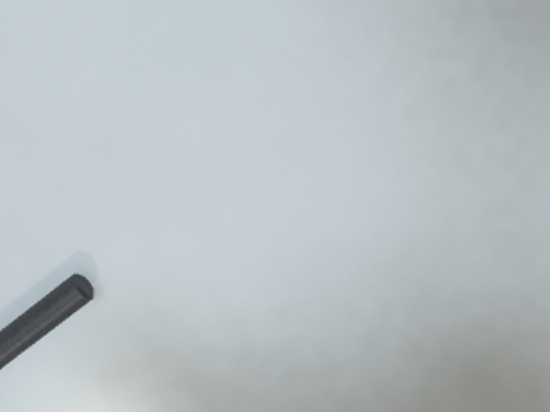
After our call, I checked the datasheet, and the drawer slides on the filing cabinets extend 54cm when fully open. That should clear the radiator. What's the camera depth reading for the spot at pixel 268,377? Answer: Measured from the camera, the spot at pixel 268,377 is 22.8cm away.
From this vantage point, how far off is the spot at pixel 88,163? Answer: The camera sees the spot at pixel 88,163 at a depth of 20.3cm.
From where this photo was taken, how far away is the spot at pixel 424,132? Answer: The z-distance from the camera to the spot at pixel 424,132 is 20.4cm.
